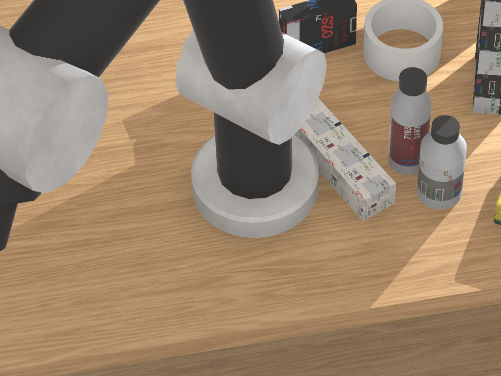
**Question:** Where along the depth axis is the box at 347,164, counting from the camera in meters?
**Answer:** About 1.94 meters

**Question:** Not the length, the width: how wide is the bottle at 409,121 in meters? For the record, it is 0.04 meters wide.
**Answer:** 0.04 meters

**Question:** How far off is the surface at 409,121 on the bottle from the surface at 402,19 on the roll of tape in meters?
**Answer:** About 0.22 meters

